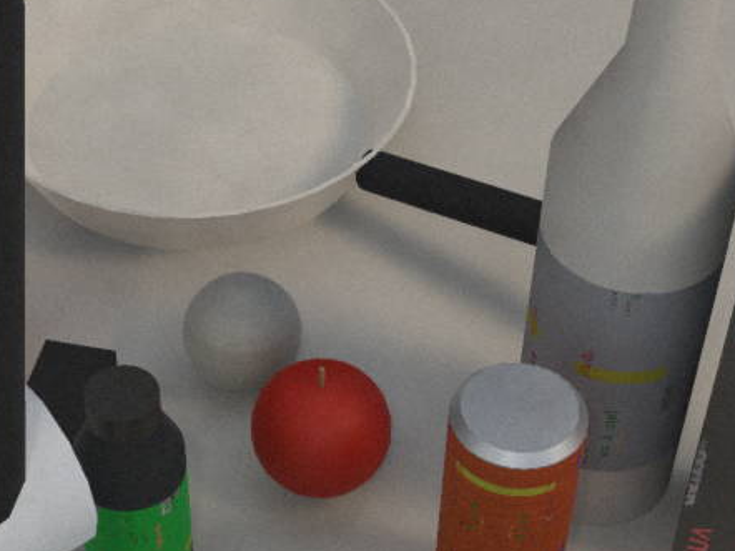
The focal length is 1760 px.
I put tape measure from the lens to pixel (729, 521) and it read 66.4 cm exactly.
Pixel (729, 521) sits 66.4 cm from the camera.
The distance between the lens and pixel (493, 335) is 78.7 cm.
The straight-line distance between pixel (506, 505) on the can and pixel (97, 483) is 14.8 cm.
